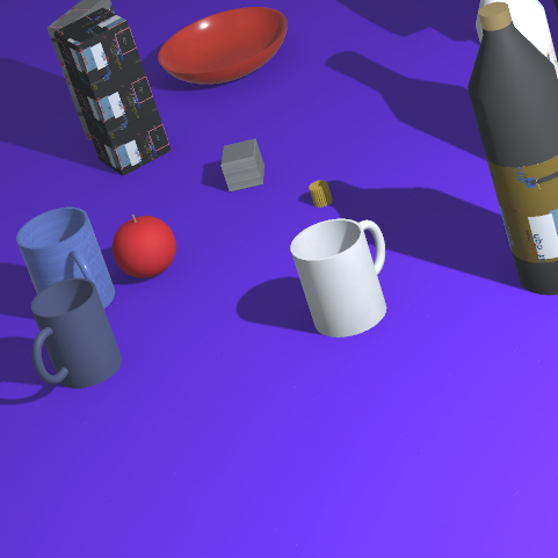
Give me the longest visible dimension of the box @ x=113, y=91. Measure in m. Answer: 0.2 metres.
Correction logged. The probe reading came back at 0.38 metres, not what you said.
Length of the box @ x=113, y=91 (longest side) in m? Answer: 0.38 metres.
